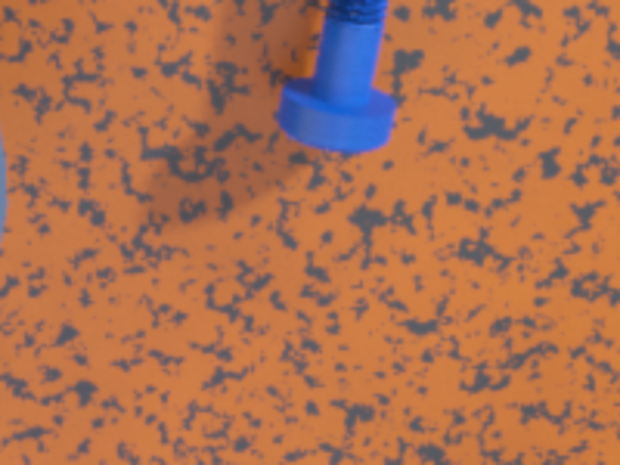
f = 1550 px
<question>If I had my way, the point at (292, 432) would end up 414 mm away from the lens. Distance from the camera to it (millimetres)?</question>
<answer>359 mm</answer>
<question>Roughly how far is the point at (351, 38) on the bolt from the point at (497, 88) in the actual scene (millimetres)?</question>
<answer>41 mm</answer>
